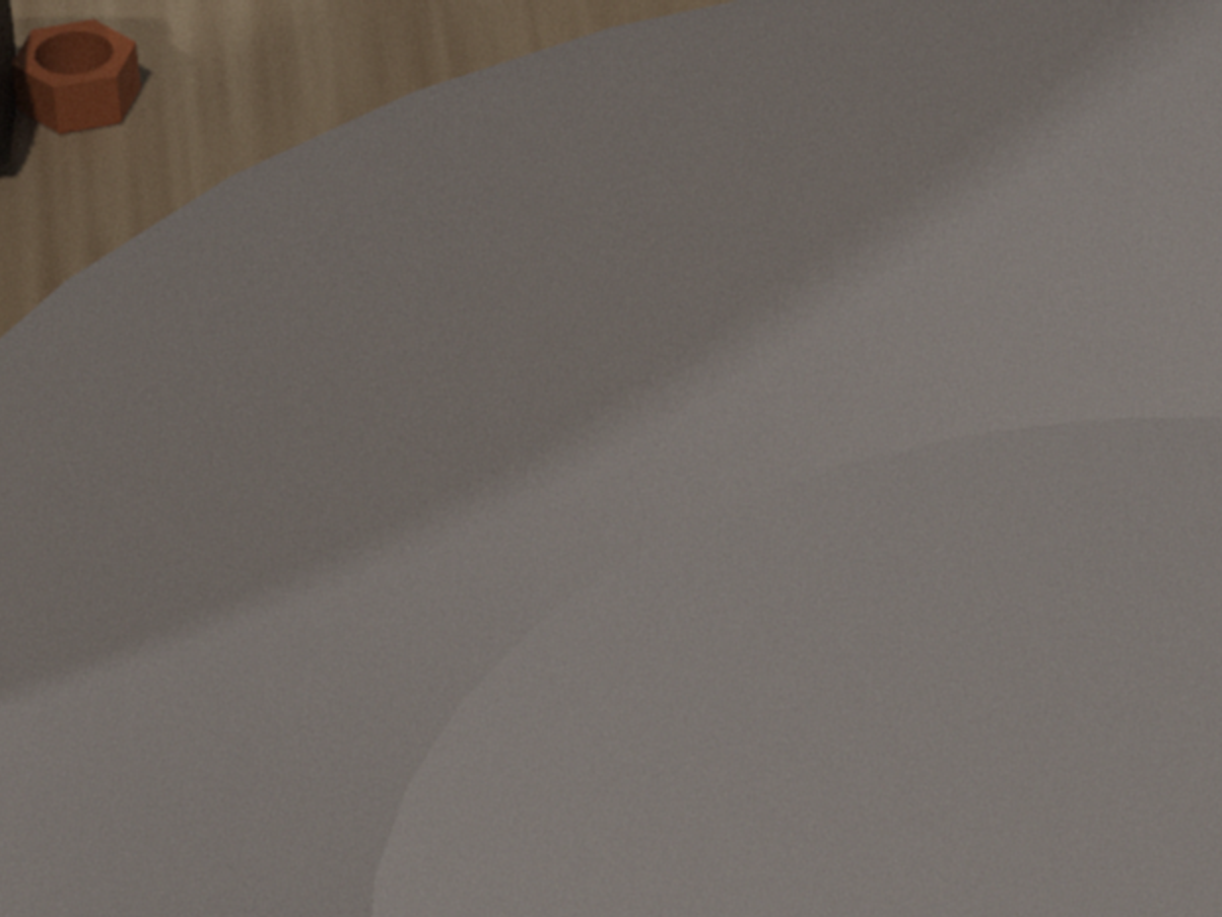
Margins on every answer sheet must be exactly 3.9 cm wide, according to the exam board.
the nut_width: 1.1 cm
